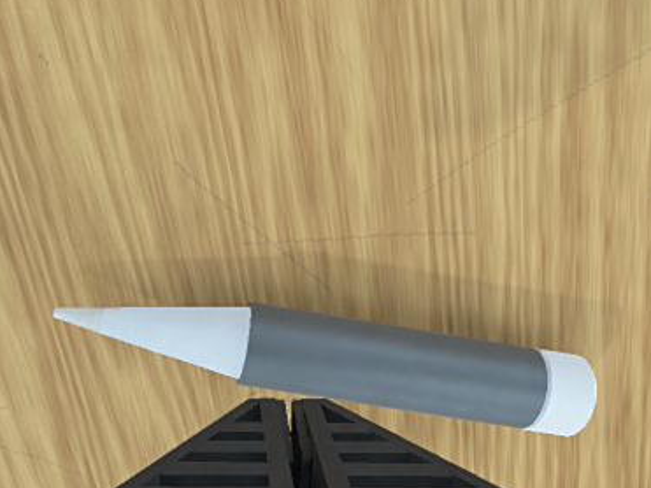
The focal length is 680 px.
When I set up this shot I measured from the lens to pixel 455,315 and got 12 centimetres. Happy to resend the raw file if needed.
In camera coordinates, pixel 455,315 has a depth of 12 centimetres.
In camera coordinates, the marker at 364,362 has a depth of 10.6 centimetres.
